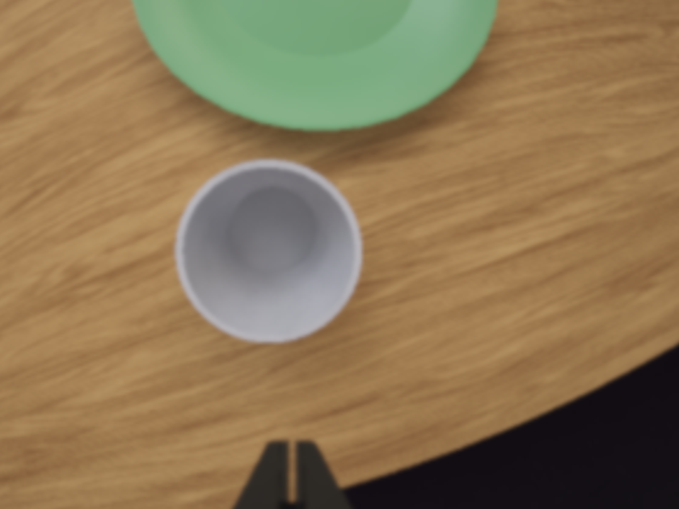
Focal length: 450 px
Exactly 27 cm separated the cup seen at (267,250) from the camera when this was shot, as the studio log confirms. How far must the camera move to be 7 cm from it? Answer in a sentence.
It works out to 20 cm.

